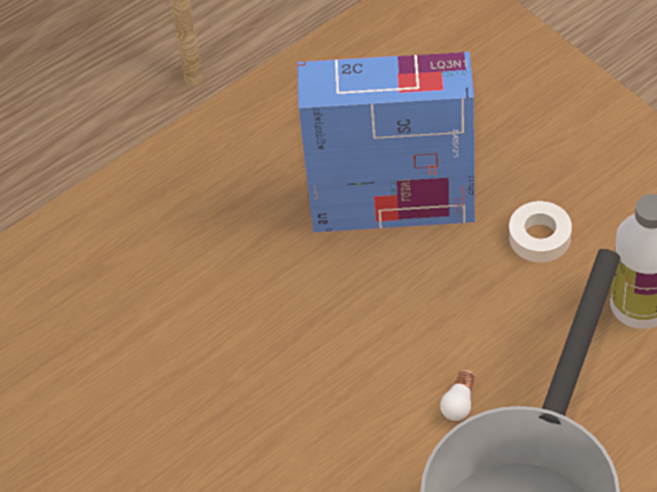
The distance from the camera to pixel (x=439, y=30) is 2.1 m.
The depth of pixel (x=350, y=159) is 1.9 m.
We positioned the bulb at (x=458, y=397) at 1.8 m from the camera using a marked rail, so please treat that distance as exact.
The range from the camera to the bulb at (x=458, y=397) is 1.8 m.
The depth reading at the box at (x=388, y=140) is 1.8 m.
